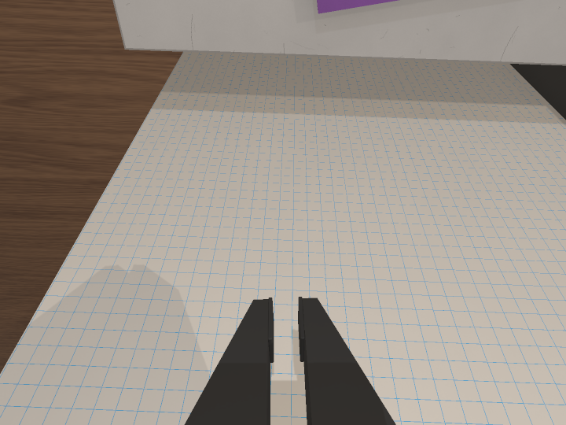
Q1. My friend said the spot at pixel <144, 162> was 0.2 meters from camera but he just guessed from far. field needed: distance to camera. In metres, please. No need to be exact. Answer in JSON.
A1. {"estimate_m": 0.3}

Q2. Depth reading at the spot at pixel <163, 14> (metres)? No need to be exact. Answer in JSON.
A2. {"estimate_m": 0.26}

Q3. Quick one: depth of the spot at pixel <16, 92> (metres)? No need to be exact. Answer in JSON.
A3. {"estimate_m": 1.25}

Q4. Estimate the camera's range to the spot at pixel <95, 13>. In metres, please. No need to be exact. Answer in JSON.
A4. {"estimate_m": 1.08}

